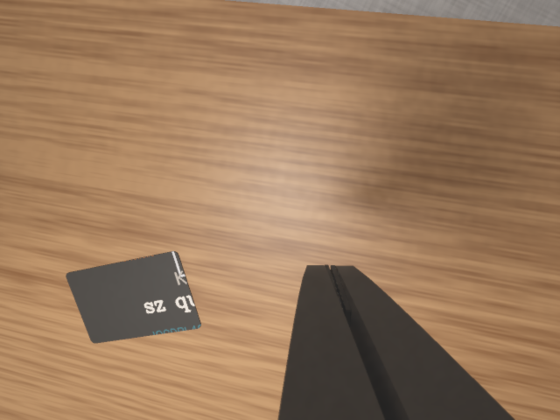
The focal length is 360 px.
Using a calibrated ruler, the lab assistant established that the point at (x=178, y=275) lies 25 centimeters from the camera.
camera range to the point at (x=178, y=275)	25 centimeters
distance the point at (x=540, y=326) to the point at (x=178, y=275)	22.9 centimeters
